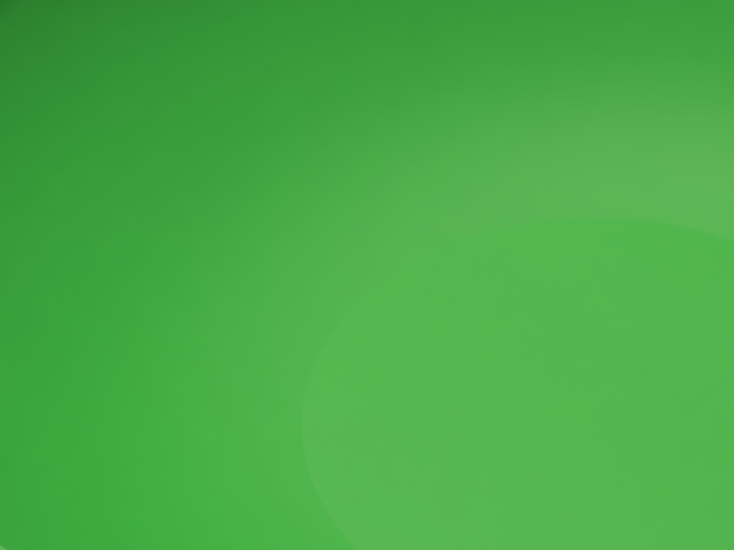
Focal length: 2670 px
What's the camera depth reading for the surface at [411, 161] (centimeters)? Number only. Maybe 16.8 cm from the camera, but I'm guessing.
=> 39
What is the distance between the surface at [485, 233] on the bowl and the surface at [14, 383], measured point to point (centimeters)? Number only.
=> 7.8
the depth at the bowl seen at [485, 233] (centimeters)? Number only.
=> 38.2
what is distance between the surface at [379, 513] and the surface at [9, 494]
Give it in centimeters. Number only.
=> 5
